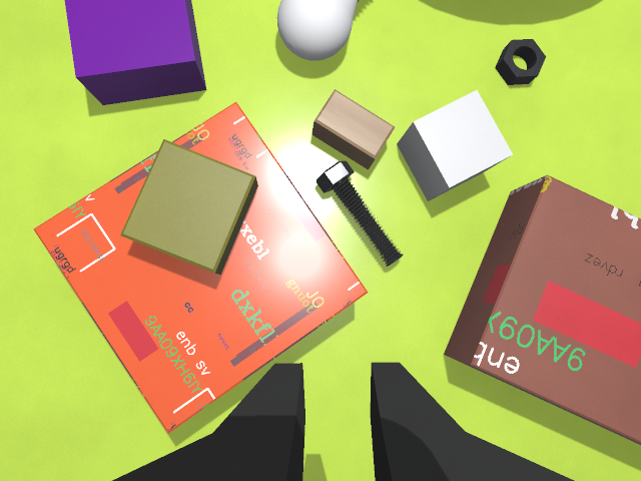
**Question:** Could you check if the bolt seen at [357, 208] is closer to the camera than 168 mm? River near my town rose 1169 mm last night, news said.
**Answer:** no

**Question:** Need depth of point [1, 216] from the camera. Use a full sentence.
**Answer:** Point [1, 216] has a depth from the camera of 231 mm.

